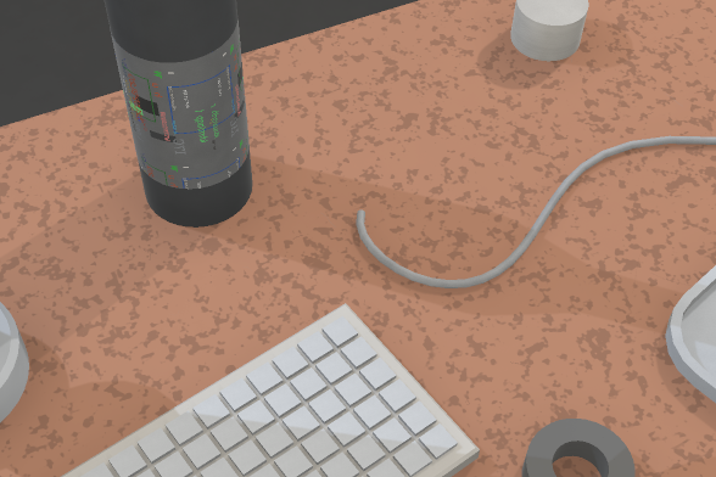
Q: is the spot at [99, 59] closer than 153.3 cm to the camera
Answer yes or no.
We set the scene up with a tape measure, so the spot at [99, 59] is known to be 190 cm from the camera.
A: No.
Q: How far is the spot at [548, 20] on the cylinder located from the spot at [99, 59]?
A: Approximately 123.3 cm.
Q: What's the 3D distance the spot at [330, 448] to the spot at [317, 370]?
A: Approximately 5.5 cm.
